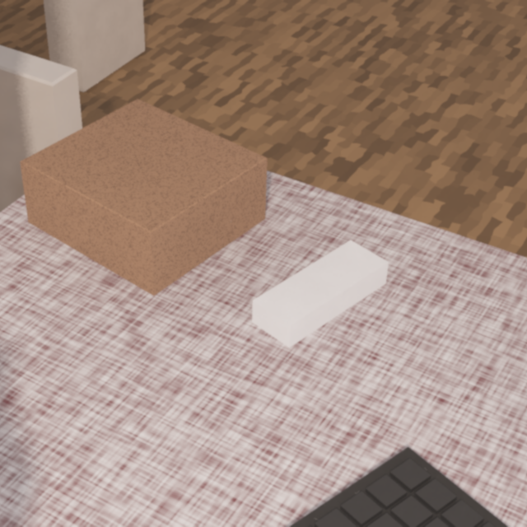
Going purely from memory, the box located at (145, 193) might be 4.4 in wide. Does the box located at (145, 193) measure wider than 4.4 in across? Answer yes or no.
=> Yes.
